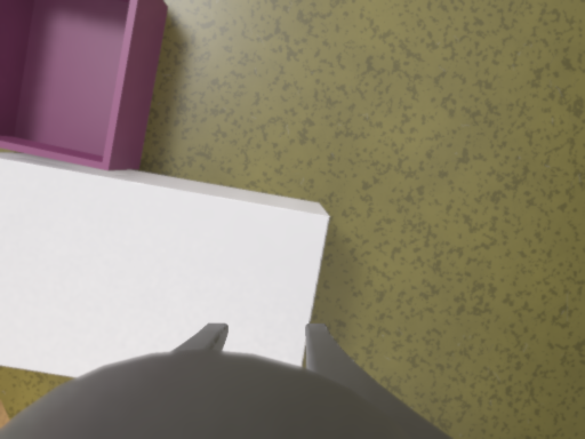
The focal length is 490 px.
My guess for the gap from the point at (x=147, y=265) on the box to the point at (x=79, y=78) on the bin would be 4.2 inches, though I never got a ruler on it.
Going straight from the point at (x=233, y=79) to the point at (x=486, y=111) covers 7 inches.
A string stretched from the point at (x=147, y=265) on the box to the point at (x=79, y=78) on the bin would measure 6.1 inches.
